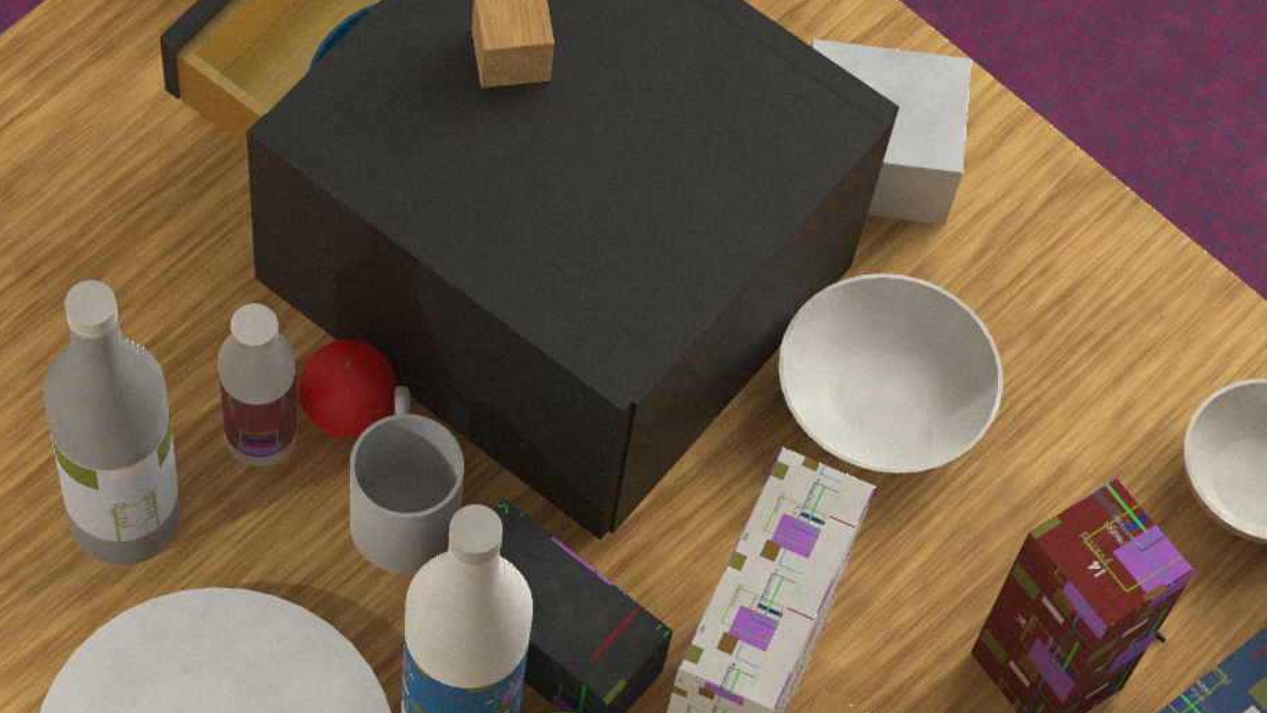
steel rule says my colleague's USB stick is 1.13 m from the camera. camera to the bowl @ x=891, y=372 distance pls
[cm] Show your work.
Real span: about 14.8 cm
Edges: (780, 372), (1001, 372)
Span in the image = 1001 - 780 = 221 px
Focal length: about 3100 px
Distance = focal length * real span / span in the image = 3100 * 14.8 / 221 = 207.6 cm
